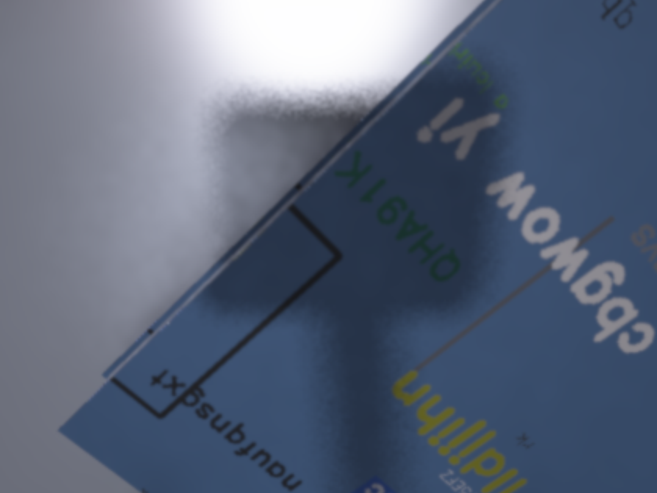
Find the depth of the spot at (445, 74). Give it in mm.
80 mm
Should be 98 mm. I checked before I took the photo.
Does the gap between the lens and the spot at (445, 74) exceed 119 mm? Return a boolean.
False
